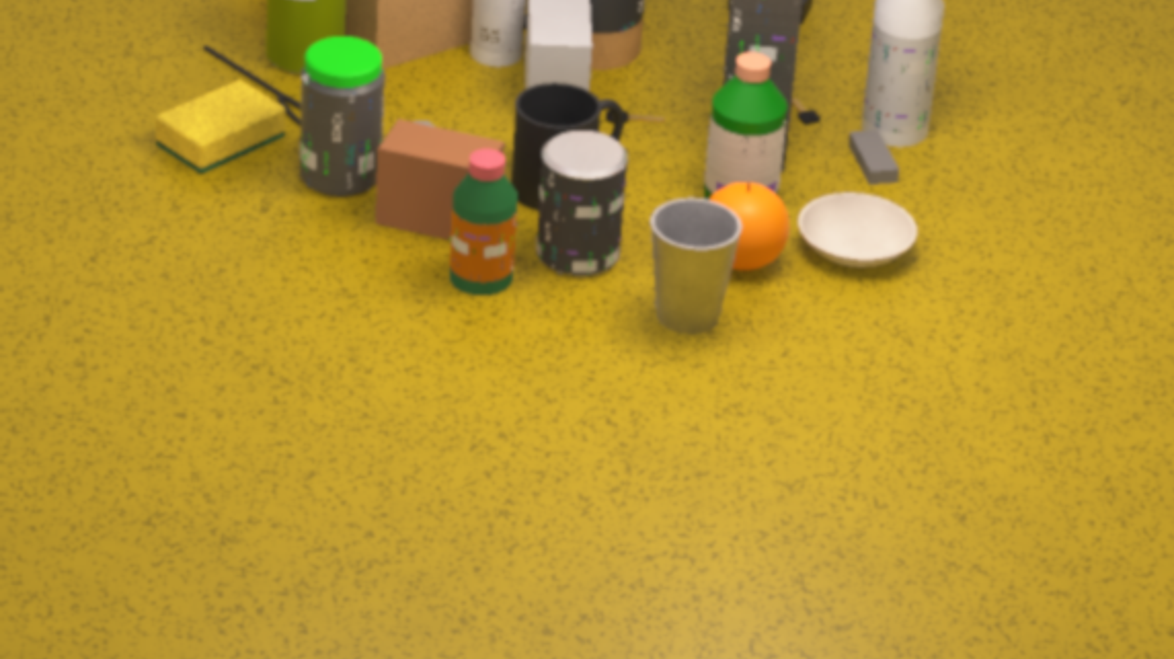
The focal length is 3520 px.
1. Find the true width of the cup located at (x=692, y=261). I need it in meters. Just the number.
0.07
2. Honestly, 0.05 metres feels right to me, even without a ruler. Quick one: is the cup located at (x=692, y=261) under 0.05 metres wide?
no
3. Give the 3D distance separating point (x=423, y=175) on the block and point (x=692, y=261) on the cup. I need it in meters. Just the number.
0.27
